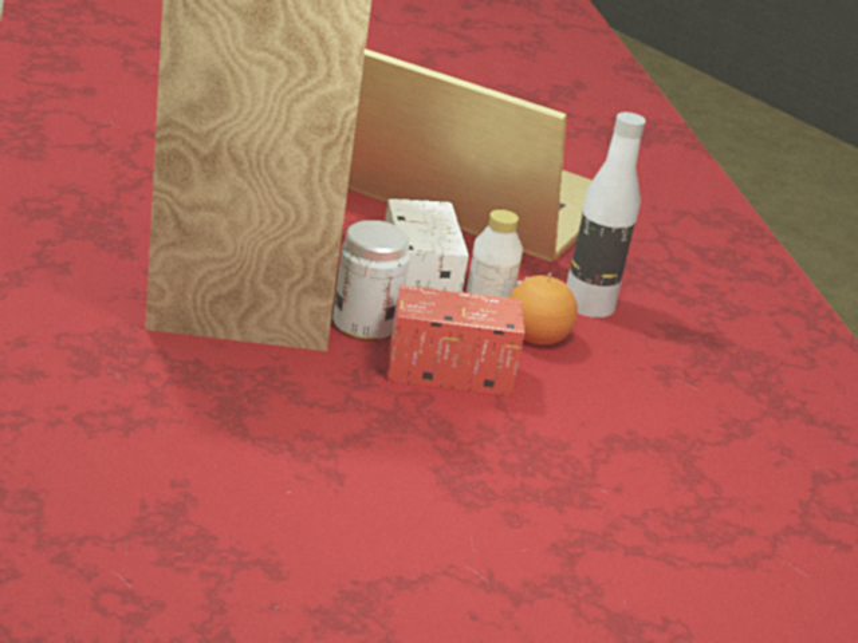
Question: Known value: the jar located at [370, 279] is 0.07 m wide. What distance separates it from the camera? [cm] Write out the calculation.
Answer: Physical size = 7.0 cm (from the question)
Endpoints: (338, 275), (404, 285)
Size in pixels = √((404 − 338)² + (285 − 275)²) = 67 px
Focal length ≈ 1510 px
Depth = focal length × physical size / size in pixels = 1510 × 7.0 / 67 = 157.8 cm
